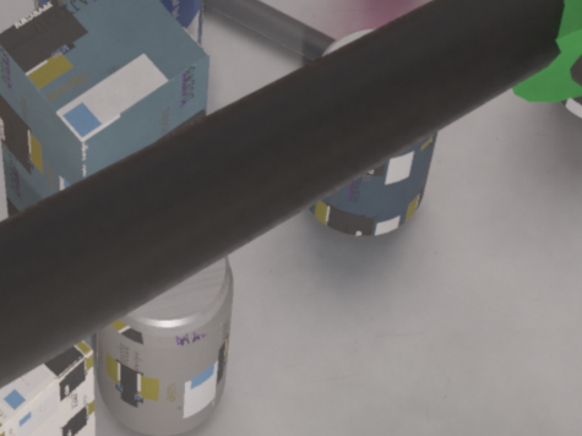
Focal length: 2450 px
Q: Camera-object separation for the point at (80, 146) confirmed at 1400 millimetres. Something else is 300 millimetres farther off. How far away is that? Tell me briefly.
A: Going by the figure you gave, it's 1700 millimetres.
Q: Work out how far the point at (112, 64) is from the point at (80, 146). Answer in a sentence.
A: In the real scene, the point at (112, 64) and the point at (80, 146) are separated by 53 millimetres, point to point.
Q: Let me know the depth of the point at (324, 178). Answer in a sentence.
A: The distance between the lens and the point at (324, 178) is 1125 millimetres.
